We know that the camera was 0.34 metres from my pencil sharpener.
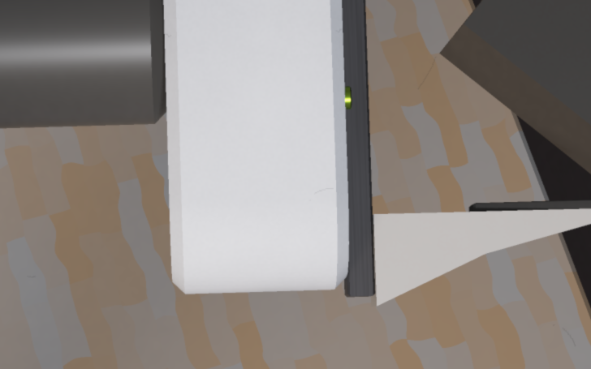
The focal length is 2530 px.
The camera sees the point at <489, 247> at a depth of 0.55 metres.
